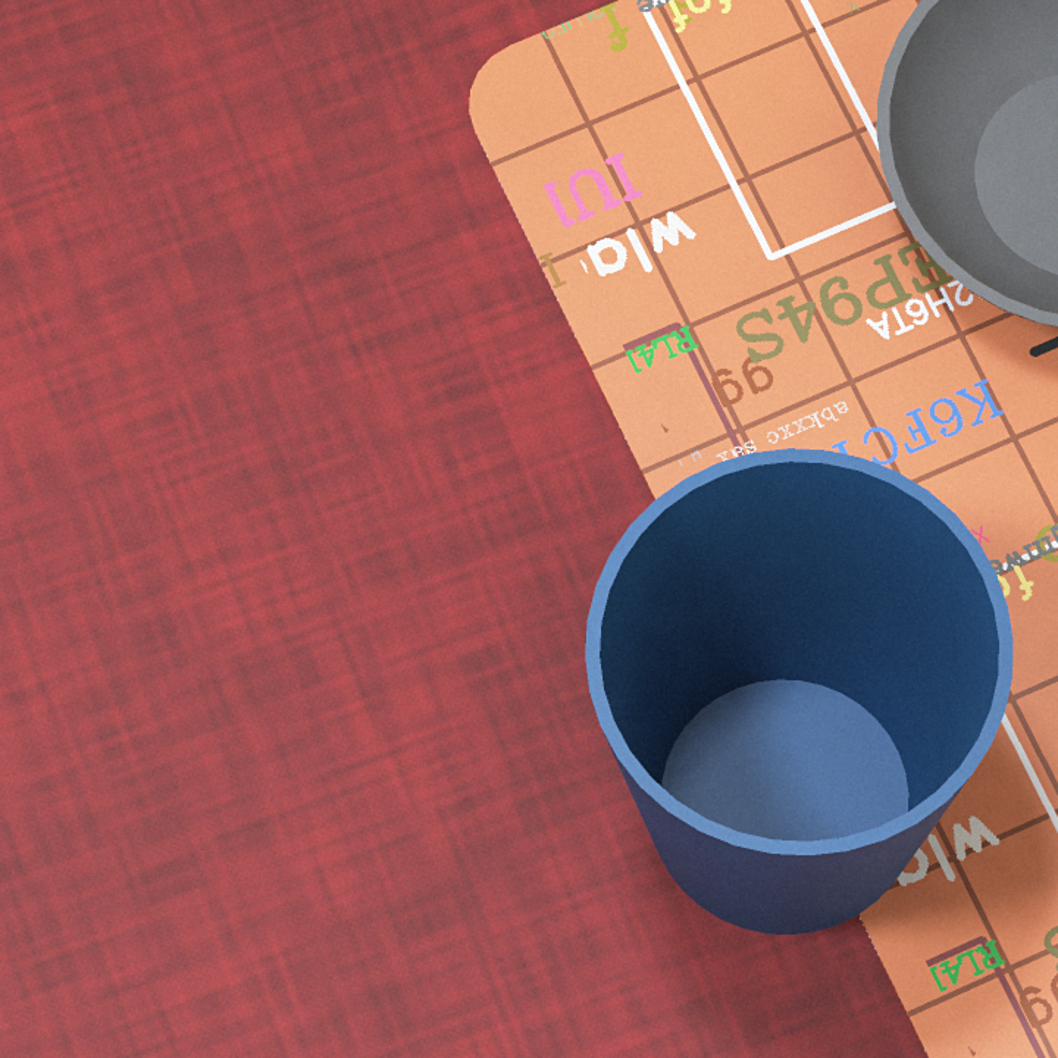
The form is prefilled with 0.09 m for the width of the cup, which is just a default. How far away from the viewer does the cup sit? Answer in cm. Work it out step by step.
Physical span ≈ 8.8 cm
Edge pixels: (619, 765), (1001, 592)
Span in pixels = √((1001 − 619)² + (765 − 592)²) = 419 px
Focal length ≈ 5170 px
Distance from the camera = focal length × physical span ÷ span in pixels = 5170 × 8.8 ÷ 419 = 108.6 cm
